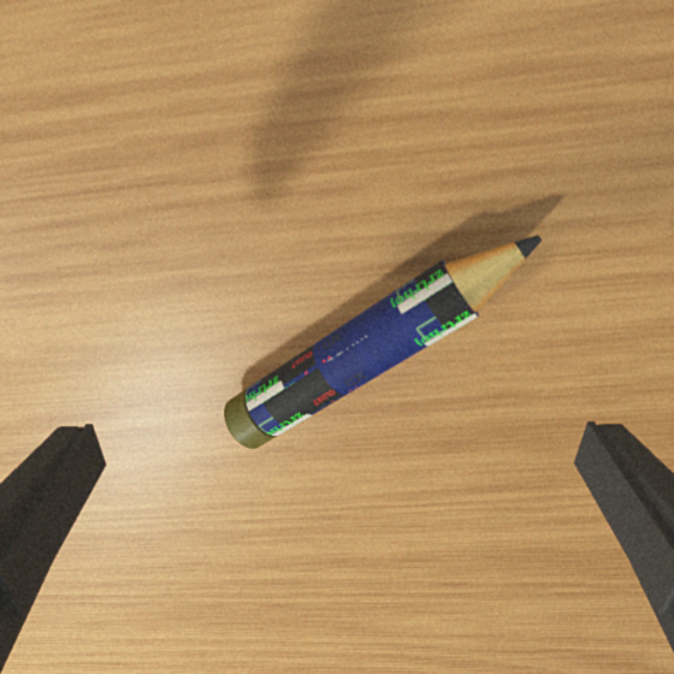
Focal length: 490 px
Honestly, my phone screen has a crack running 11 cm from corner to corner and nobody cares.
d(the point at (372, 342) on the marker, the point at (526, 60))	7.7 cm
